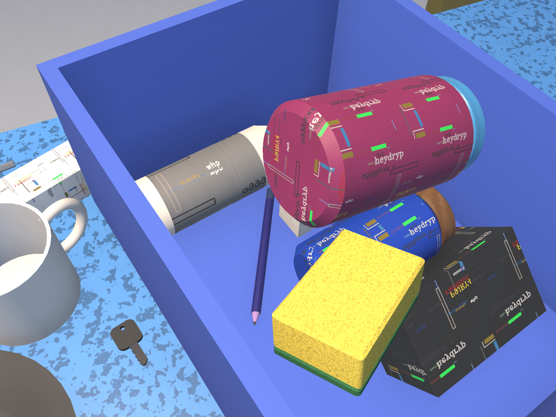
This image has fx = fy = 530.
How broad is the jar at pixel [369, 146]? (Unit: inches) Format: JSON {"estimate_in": 3.1}
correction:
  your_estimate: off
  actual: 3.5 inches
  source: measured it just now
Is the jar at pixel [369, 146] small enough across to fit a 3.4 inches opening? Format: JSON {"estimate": false}
